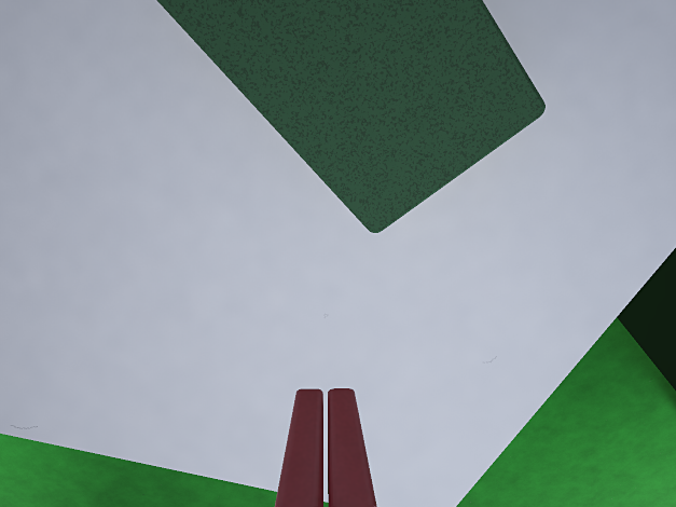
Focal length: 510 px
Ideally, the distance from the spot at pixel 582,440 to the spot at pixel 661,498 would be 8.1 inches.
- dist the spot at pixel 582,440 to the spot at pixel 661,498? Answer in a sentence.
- As the crow flies, the spot at pixel 582,440 to the spot at pixel 661,498 is 16.9 inches.
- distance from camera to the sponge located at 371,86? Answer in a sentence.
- Along the camera's viewing axis, the sponge located at 371,86 is 5.5 inches out.
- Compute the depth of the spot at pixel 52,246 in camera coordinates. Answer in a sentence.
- The z-distance from the camera to the spot at pixel 52,246 is 7.5 inches.
